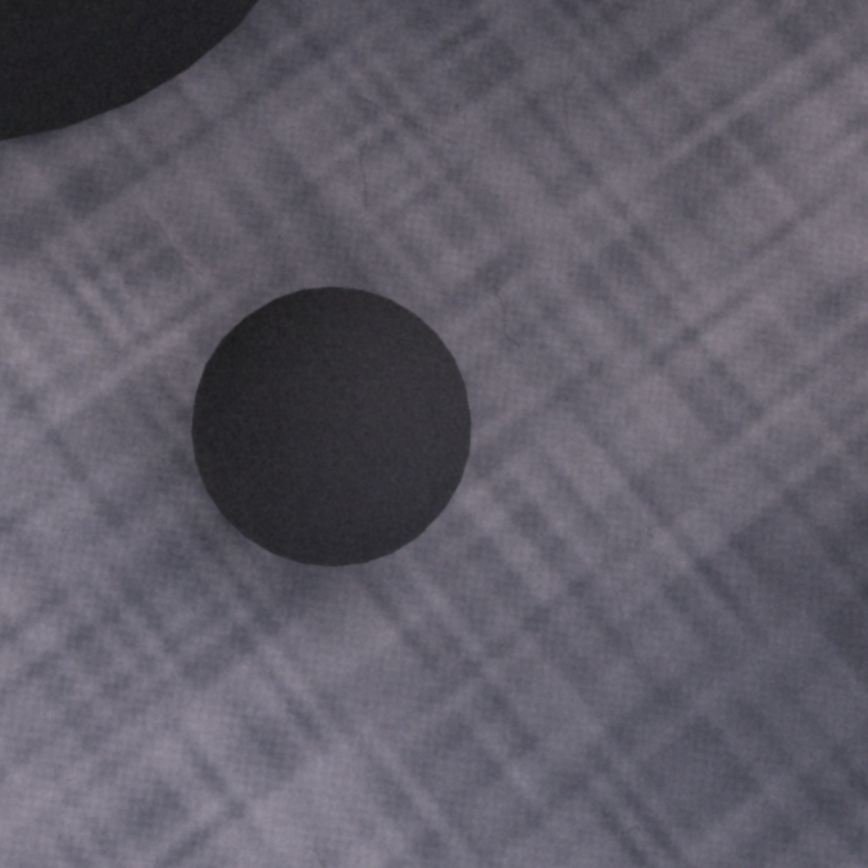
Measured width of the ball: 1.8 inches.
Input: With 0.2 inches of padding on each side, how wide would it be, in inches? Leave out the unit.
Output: 2.2
